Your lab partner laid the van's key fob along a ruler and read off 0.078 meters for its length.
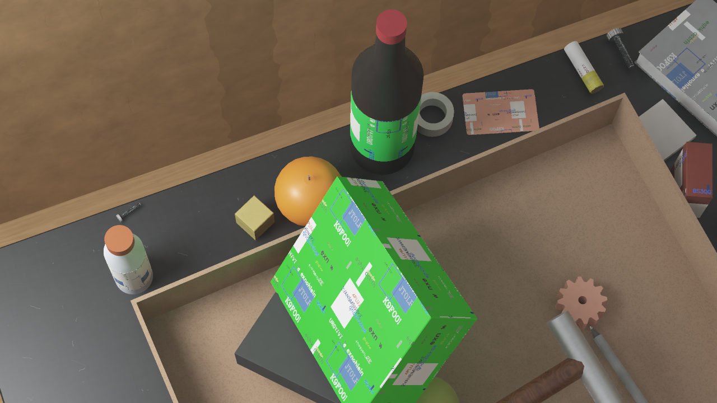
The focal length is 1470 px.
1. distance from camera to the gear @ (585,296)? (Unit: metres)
1.63 meters
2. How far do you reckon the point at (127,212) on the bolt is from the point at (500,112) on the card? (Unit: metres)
0.45 meters
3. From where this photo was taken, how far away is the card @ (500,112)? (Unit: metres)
1.74 meters
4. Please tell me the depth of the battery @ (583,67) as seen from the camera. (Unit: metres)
1.74 meters
